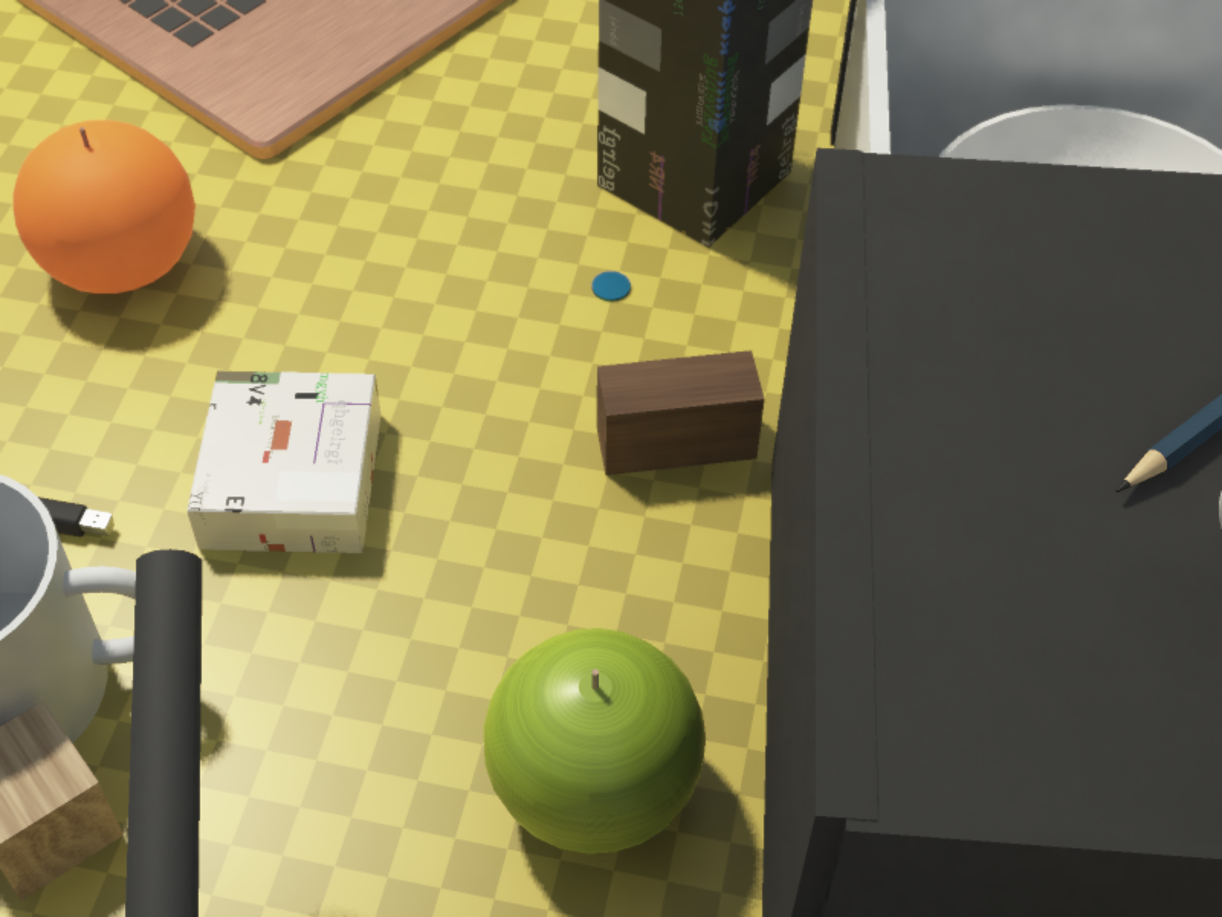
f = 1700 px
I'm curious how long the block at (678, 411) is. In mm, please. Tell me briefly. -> The longest visible dimension of the block at (678, 411) is 73 millimeters.
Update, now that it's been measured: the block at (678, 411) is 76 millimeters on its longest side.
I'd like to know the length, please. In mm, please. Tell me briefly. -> The overall length of the block at (678, 411) works out to 76 millimeters.
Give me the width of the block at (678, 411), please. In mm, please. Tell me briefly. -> The width across the block at (678, 411) works out to 52 millimeters.
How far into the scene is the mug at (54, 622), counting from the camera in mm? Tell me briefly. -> Relative to the camera, the mug at (54, 622) sits at a depth of 663 millimeters.
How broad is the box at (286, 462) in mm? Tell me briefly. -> The width of the box at (286, 462) is 78 millimeters.
